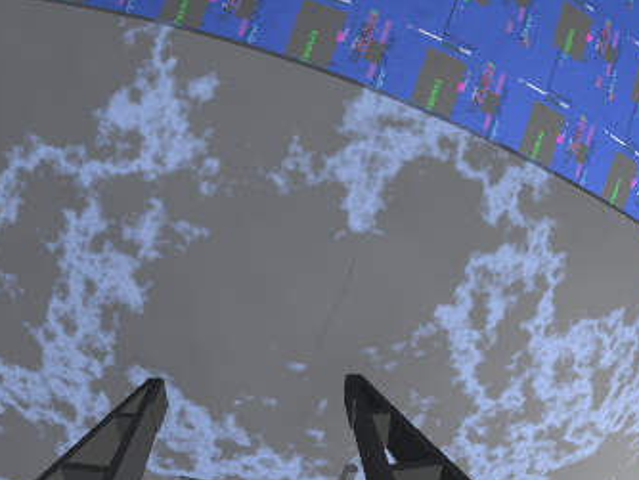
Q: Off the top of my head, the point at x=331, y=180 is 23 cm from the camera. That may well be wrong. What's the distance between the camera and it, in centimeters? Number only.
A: 14.6
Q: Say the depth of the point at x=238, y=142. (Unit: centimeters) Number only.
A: 14.1
